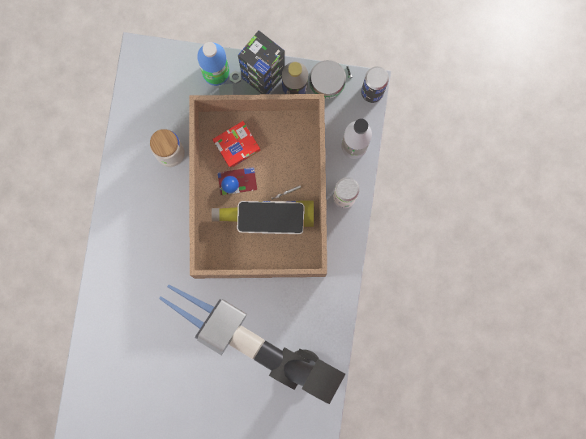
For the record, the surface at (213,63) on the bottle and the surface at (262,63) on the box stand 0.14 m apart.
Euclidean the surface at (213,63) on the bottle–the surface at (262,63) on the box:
0.14 m.
